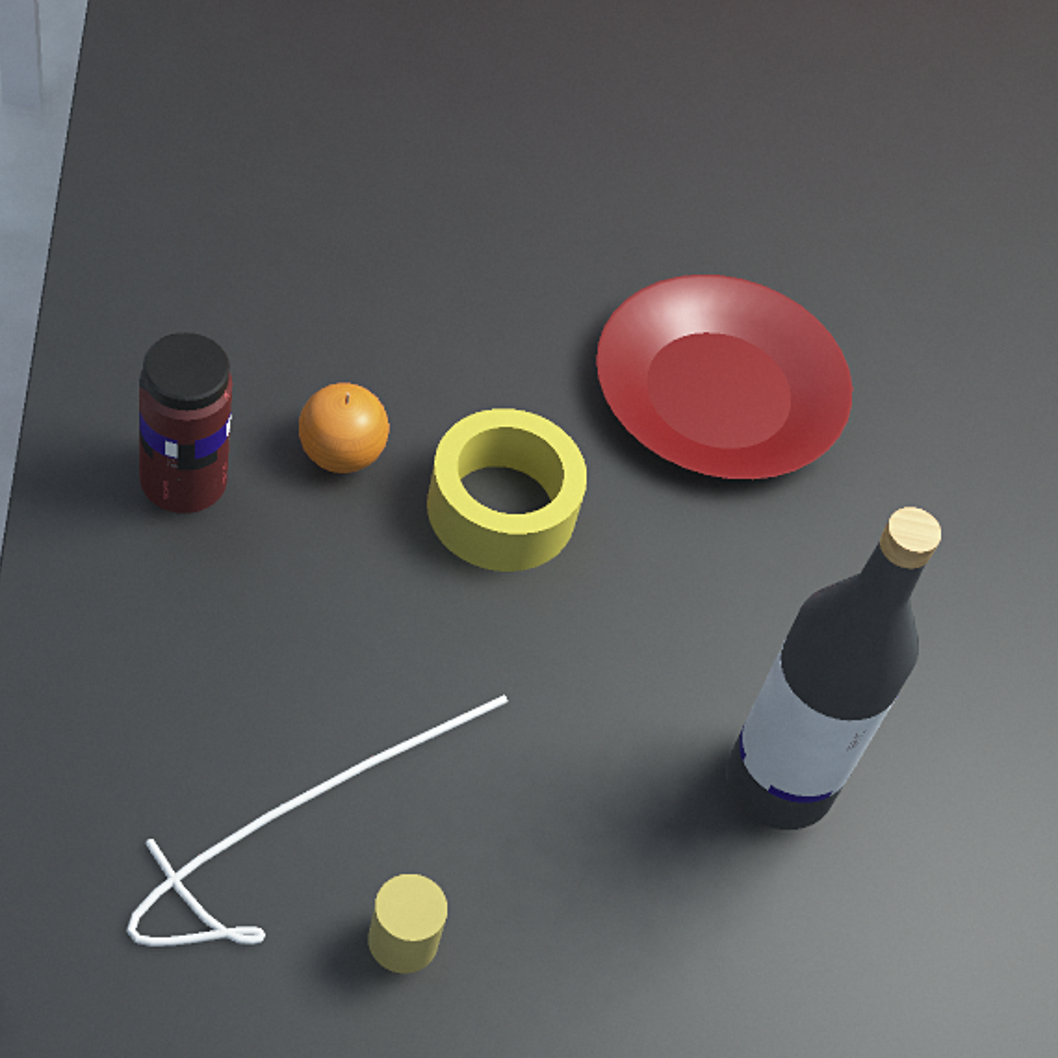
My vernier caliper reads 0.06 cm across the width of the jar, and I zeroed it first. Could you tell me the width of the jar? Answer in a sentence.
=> Roughly 0.06 m. The 0.06 cm figure must have the wrong number or unit.
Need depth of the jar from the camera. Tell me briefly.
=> Depth: 1.41 m.
